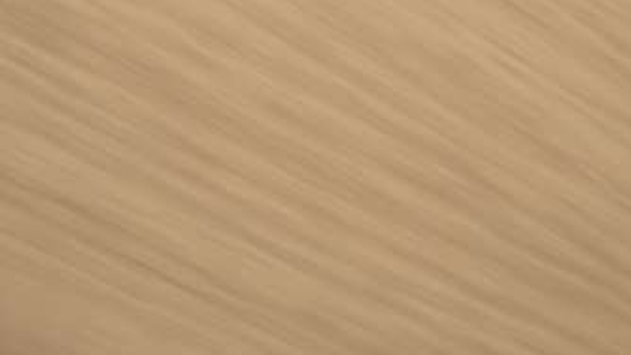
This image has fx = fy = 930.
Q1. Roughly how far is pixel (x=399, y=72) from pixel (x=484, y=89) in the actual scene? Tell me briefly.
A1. Taking depth into account, pixel (x=399, y=72) and pixel (x=484, y=89) are 28 millimetres apart.

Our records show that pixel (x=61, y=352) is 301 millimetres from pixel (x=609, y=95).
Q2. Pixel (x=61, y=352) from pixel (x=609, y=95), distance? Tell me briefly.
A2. Straight-line distance, pixel (x=61, y=352) to pixel (x=609, y=95): 301 millimetres.

